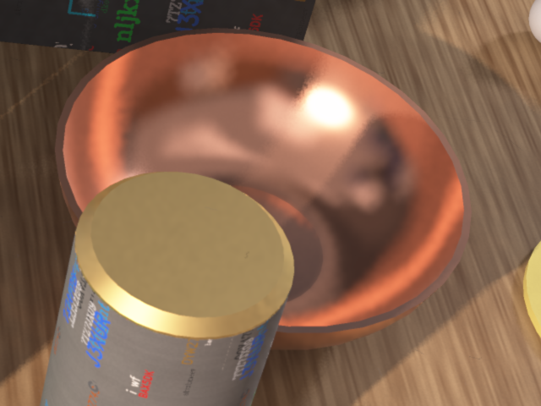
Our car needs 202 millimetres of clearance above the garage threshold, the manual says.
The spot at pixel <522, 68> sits 804 millimetres from the camera.
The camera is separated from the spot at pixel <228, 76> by 710 millimetres.
